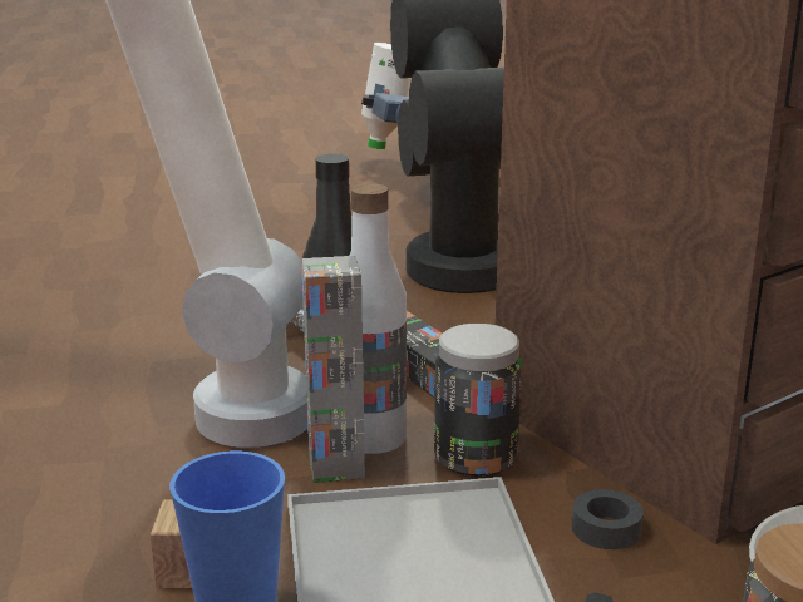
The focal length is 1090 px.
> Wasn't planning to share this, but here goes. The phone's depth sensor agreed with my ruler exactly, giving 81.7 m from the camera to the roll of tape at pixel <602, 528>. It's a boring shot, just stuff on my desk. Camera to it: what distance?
About 81.7 cm, going by the photo. Is 81.7 m a typo?
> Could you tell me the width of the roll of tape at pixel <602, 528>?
5.2 cm
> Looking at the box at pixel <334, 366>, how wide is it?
4.4 cm
